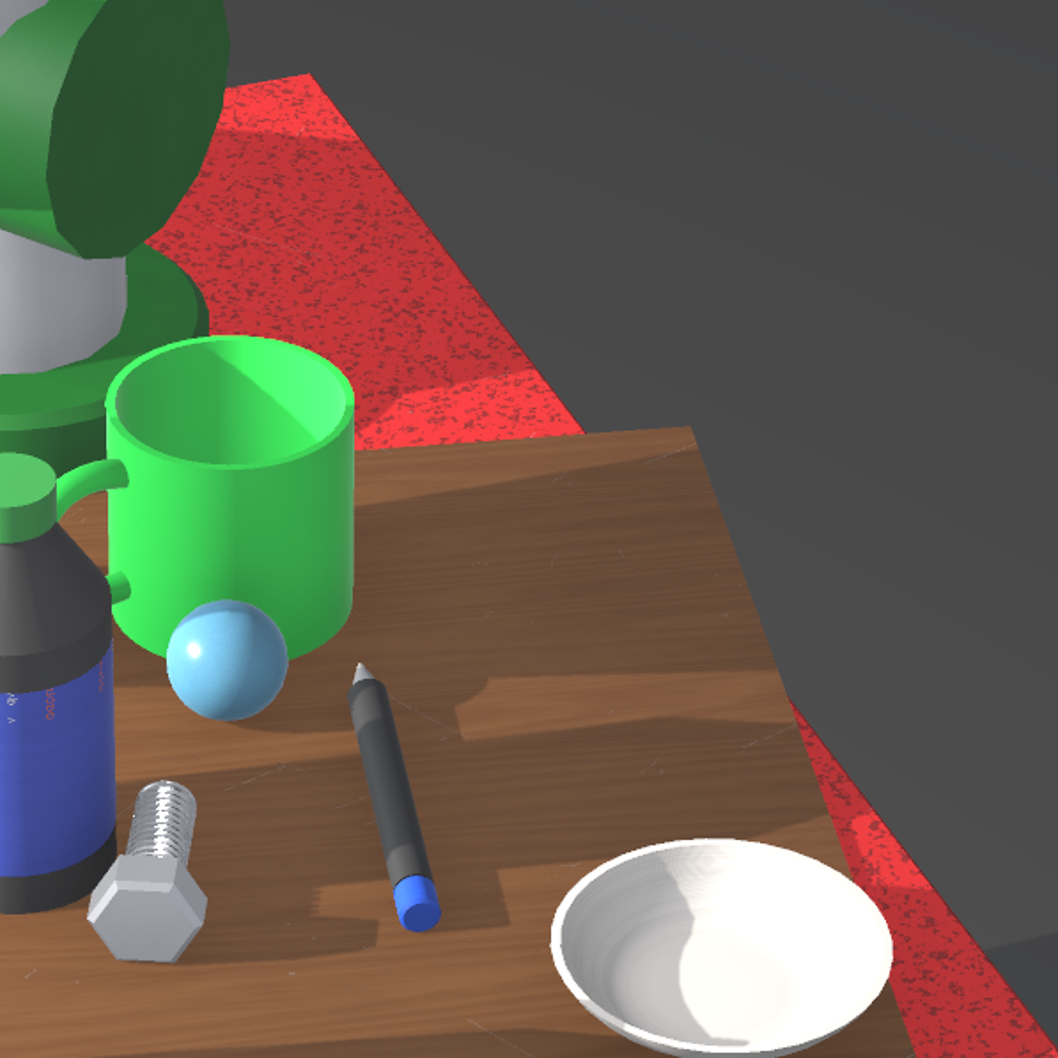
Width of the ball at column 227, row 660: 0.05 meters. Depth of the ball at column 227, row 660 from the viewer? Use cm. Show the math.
Real size = 5.0 cm (from the question)
Edge pixels: (167, 661), (286, 661)
Apparent size = 286 − 167 = 119 px
Focal length ≈ 5380 px
Distance from the camera = focal length × real size / apparent size = 5380 × 5.0 / 119 = 226.1 cm
